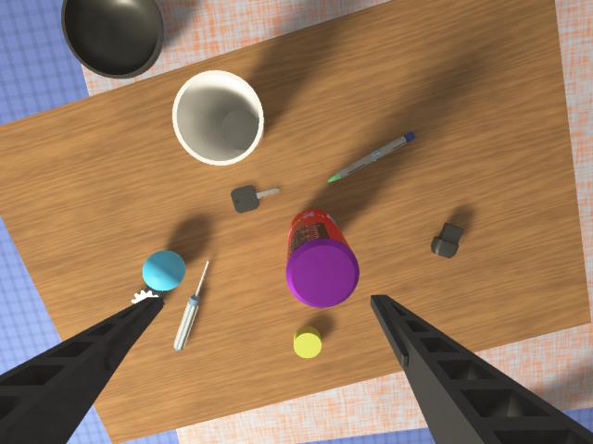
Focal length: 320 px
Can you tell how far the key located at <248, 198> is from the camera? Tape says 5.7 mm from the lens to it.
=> 5.7 mm can't be right. It looks like about 346 mm.
